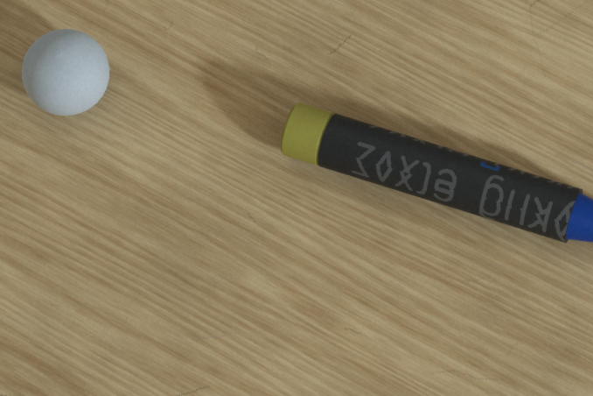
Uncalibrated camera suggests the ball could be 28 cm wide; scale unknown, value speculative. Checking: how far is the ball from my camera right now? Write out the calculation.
Physical size ≈ 2.7 cm
Opposite edges: (22, 72), (108, 72)
Size in pixels = 108 - 22 = 86 px
Focal length ≈ 2820 px
Distance from the camera = focal length · physical size / size in pixels = 2820 · 2.7 / 86 = 88.5 cm
